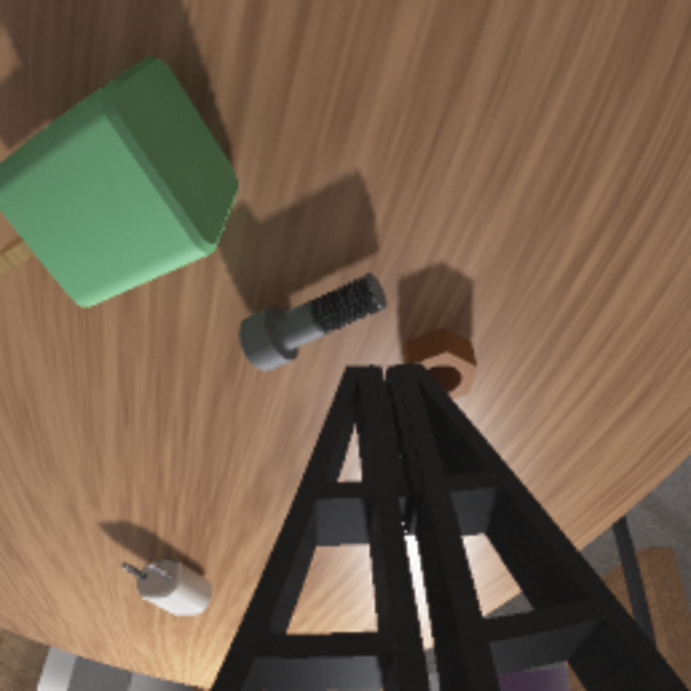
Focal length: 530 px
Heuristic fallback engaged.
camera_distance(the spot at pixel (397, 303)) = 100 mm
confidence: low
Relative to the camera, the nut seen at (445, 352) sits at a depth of 140 mm.
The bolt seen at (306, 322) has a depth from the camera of 132 mm.
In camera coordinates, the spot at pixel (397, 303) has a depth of 142 mm.
